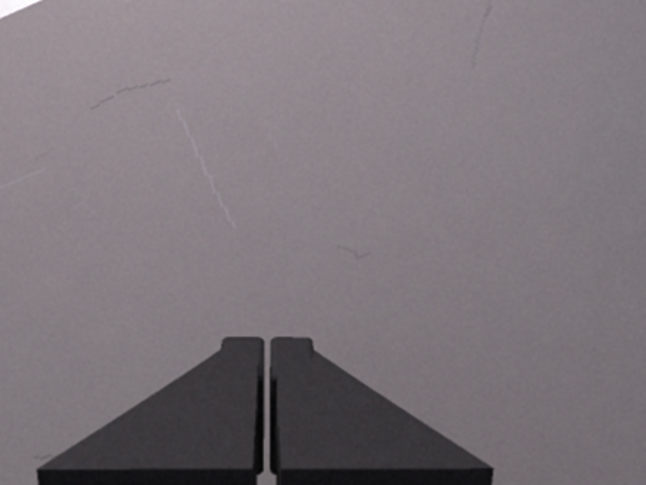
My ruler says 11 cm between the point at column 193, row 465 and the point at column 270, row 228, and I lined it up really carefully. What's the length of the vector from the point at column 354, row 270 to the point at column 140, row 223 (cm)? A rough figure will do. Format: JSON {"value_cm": 6}
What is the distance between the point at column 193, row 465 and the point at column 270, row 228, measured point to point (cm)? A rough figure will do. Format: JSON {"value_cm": 11}
